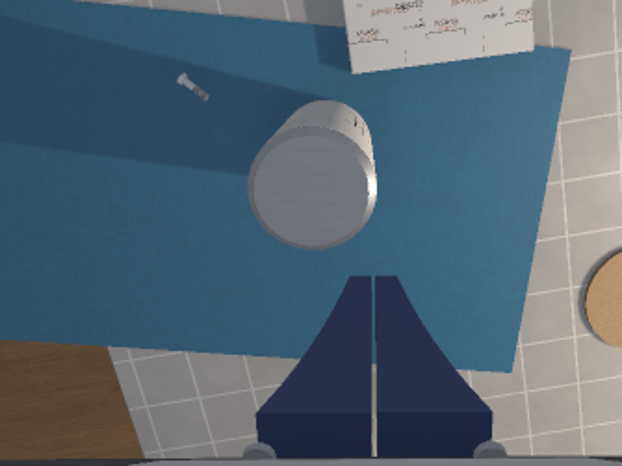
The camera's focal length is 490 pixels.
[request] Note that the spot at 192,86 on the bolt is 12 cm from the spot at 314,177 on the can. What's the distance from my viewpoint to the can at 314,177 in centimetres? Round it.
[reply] 19 cm
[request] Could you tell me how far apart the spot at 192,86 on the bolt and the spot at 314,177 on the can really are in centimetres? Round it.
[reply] 12 cm
